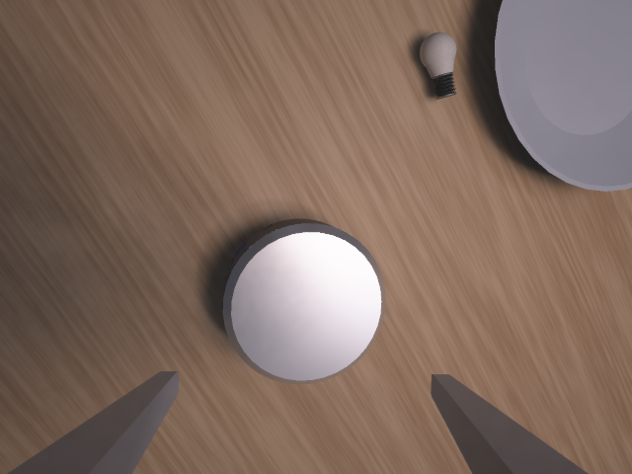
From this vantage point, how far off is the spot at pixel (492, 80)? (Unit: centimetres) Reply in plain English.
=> Somewhere near 26 cm.
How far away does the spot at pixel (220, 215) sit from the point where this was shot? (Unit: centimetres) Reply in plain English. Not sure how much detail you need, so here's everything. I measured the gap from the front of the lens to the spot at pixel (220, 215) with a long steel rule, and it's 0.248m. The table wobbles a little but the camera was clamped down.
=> 24.8 cm.
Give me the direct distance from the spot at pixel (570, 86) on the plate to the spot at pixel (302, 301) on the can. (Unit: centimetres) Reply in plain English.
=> Straight line: 21.9 cm.
